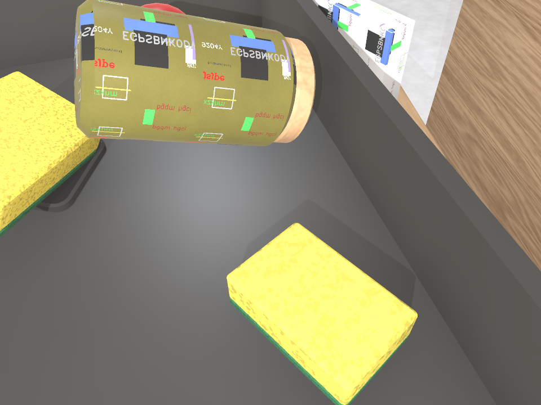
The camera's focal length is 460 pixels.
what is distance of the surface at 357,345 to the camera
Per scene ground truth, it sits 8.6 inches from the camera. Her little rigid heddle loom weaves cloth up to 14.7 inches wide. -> 8.6 inches.
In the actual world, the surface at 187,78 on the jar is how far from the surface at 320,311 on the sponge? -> 6 inches.
